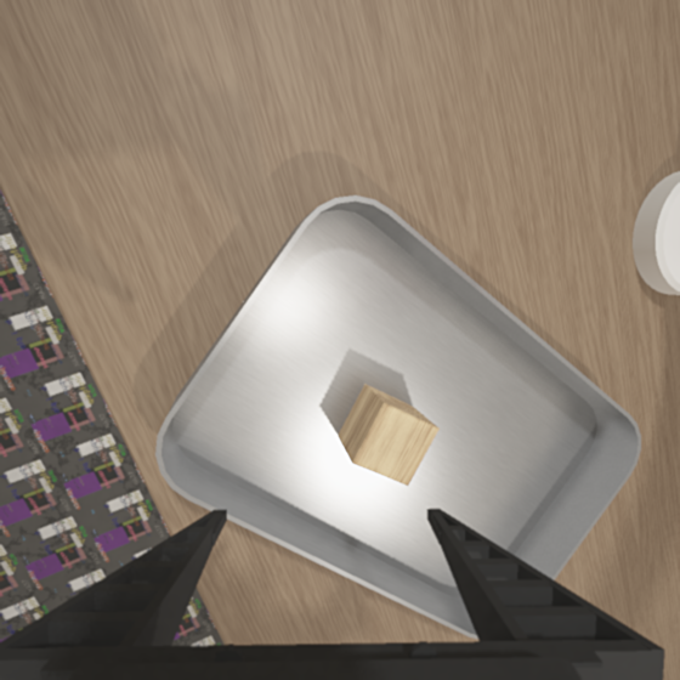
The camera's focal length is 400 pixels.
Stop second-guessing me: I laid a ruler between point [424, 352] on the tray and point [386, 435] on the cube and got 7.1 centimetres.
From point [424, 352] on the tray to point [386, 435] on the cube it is 7.1 centimetres.
